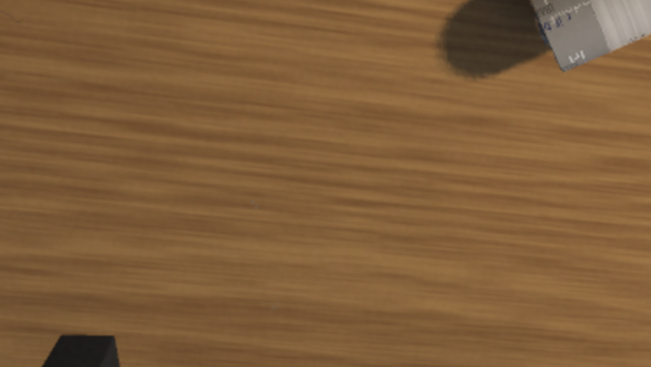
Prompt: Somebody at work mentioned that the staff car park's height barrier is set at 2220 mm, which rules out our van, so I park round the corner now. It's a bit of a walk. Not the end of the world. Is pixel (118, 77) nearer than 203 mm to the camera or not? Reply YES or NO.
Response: NO.

